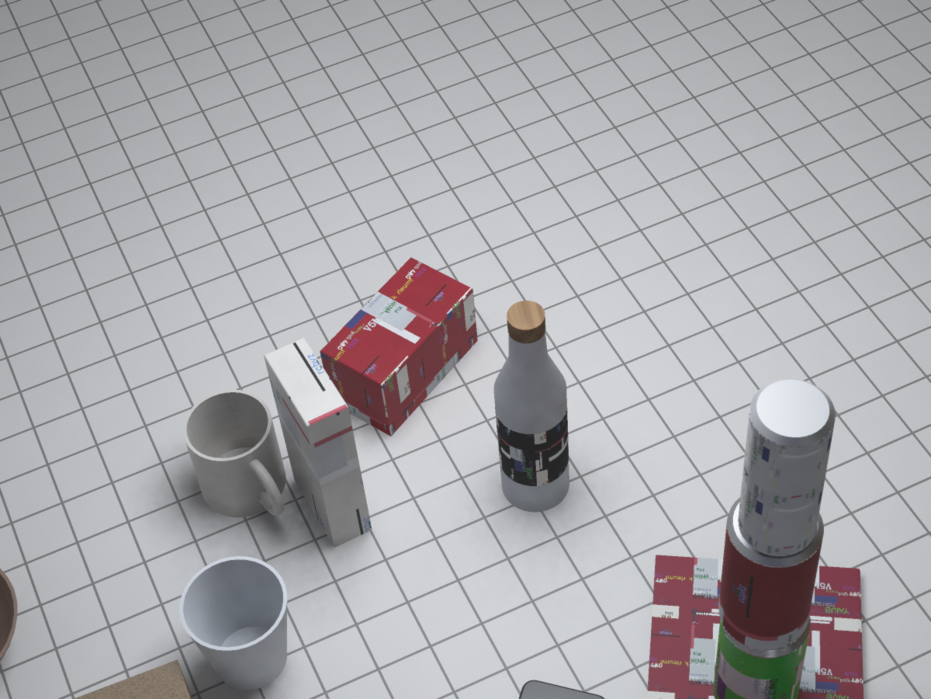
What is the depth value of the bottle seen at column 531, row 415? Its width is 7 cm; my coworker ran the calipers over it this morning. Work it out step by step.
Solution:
Physical size = 7.0 cm (your figure)
Edges: (495, 409), (566, 403)
Apparent size = √((566 − 495)² + (409 − 403)²) = 71 px
Focal length ≈ 1720 px
Distance = focal length × physical size ÷ apparent size = 1720 × 7.0 ÷ 71 = 169.6 cm
